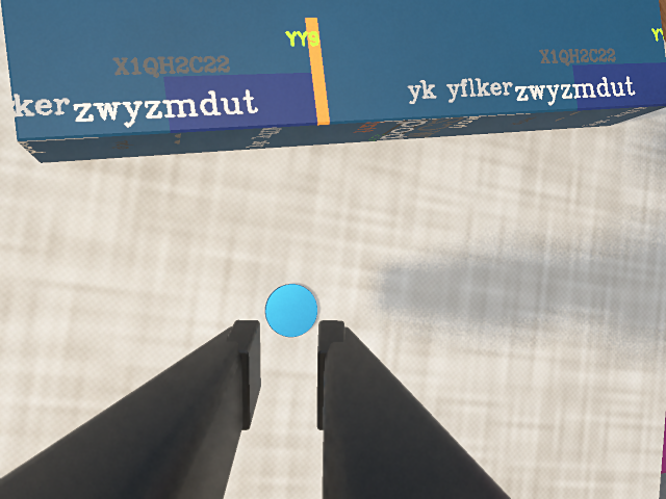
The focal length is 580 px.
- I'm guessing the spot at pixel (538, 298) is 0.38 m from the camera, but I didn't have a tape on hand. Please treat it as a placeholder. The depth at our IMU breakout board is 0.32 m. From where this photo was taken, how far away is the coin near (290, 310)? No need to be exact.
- ~0.24 m
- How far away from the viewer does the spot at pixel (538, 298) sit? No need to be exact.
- ~0.27 m
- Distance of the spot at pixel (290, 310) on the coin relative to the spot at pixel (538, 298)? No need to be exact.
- ~0.12 m
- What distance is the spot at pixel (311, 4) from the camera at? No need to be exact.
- ~0.21 m
